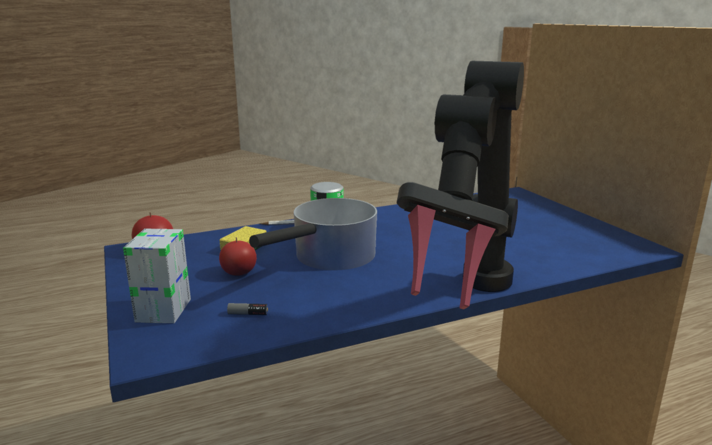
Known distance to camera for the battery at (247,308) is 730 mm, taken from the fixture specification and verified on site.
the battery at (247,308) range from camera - 730 mm.
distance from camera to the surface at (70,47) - 2901 mm.
